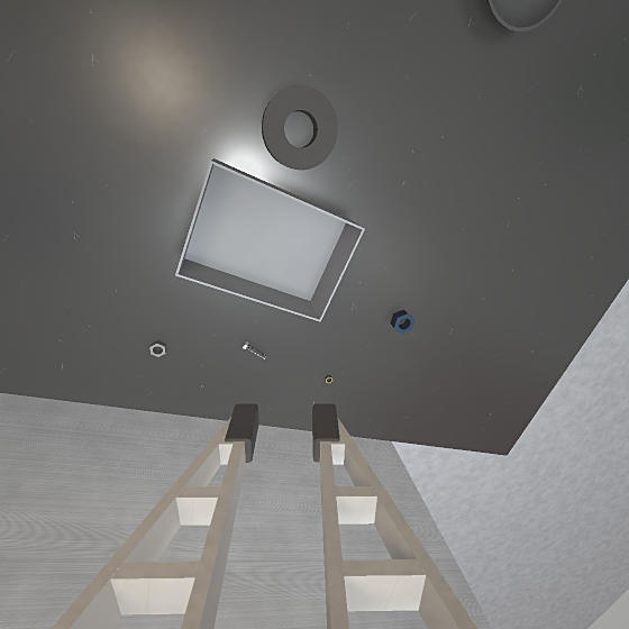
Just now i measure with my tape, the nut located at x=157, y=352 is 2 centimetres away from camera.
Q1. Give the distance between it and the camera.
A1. Roughly 41.9 centimetres. The 2 centimetres figure must have the wrong number or unit.

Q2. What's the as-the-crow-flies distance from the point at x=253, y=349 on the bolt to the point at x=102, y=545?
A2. 39.4 centimetres

